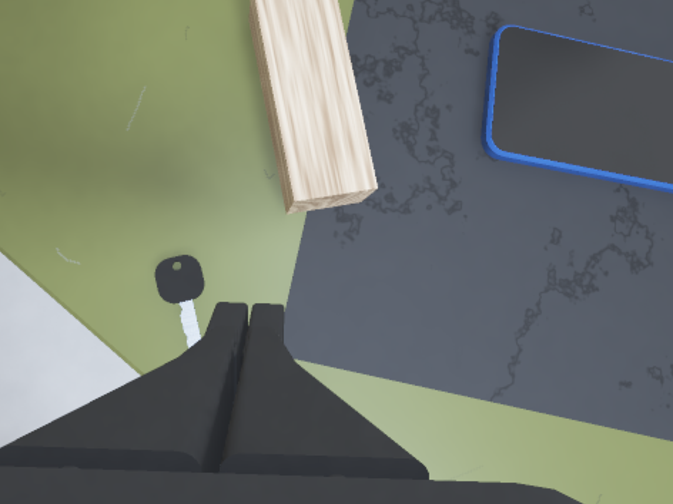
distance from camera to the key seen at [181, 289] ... 220 millimeters
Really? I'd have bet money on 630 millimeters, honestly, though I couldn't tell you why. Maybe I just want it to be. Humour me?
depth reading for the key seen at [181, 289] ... 220 millimeters
